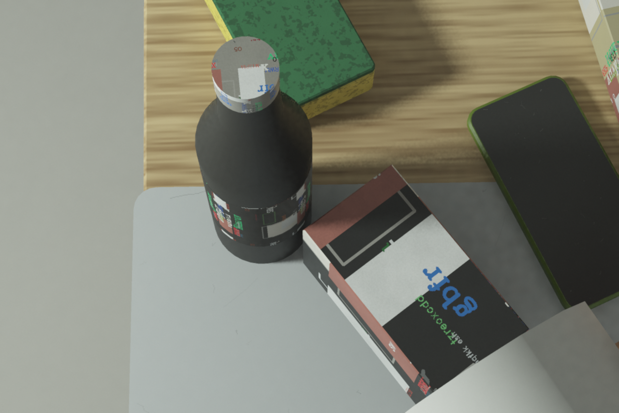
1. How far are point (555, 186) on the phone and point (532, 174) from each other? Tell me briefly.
Straight-line distance, point (555, 186) on the phone to point (532, 174): 1.6 cm.
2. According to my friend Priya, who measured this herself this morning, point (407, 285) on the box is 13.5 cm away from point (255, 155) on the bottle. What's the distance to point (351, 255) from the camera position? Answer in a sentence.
Point (351, 255) sits 73.1 cm from the camera.
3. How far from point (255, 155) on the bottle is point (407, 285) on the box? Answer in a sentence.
The segment joining point (407, 285) on the box and point (255, 155) on the bottle has a length of 13.5 cm.
